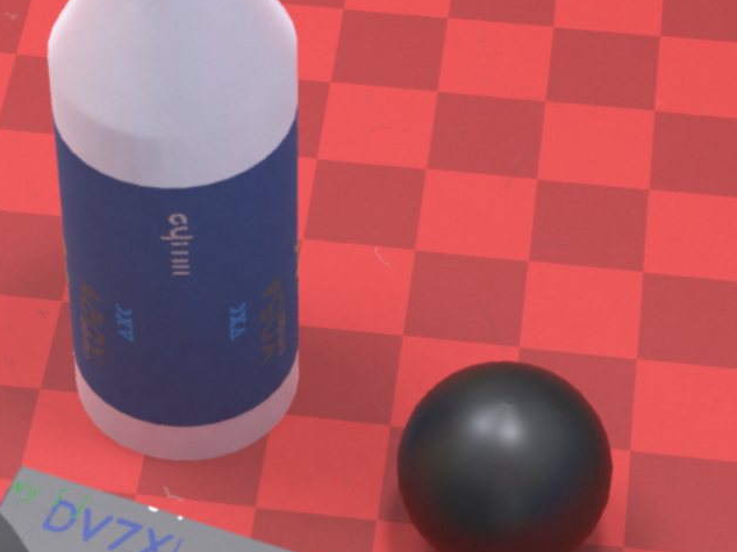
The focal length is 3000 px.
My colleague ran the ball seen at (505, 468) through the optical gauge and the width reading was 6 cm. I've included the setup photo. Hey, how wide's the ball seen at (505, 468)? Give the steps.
Actual size ≈ 6.0 cm (your figure)
Answer: 6.0 cm
